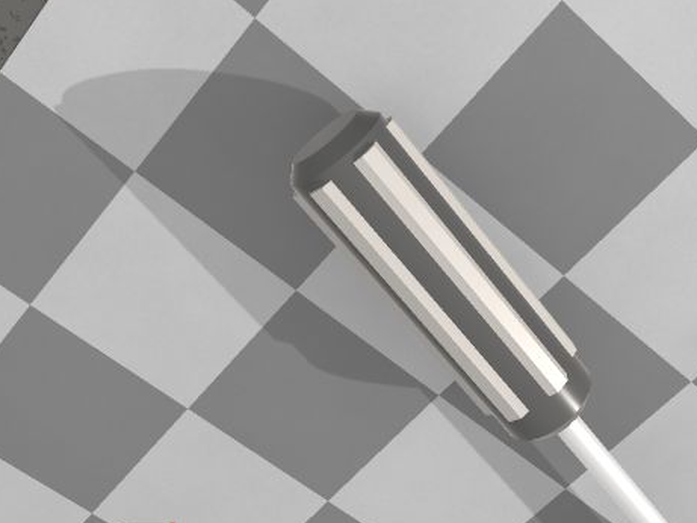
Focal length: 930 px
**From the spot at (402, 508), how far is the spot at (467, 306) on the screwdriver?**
7.2 cm

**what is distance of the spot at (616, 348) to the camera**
19.8 cm

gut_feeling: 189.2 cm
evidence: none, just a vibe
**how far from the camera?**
19.8 cm

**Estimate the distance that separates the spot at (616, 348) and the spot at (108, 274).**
11 cm

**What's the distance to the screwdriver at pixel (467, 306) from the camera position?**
17.3 cm

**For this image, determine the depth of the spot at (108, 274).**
20.2 cm

